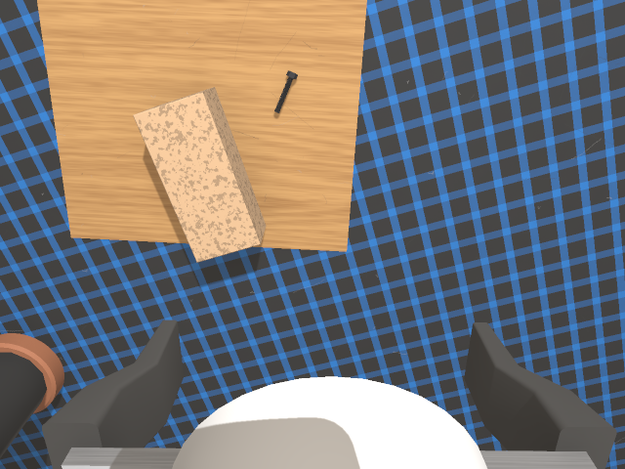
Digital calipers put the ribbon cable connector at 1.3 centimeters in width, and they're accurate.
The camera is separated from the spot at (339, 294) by 47.9 centimeters.
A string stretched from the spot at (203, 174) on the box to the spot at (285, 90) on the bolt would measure 9.7 centimeters.
